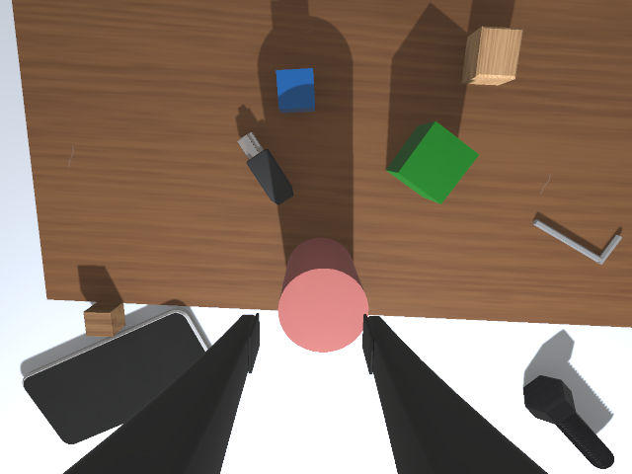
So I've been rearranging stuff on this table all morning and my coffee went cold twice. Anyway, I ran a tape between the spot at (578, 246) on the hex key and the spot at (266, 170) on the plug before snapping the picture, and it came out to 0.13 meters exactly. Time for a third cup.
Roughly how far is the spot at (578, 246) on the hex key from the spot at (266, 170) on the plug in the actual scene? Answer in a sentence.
A straight line from the spot at (578, 246) on the hex key to the spot at (266, 170) on the plug would be 0.13 meters long.
